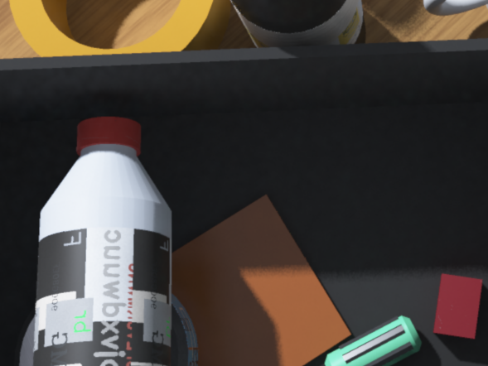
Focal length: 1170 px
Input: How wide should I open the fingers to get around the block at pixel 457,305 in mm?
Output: 21 millimetres
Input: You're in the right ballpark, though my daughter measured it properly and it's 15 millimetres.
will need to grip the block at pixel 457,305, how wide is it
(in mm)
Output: 15 millimetres
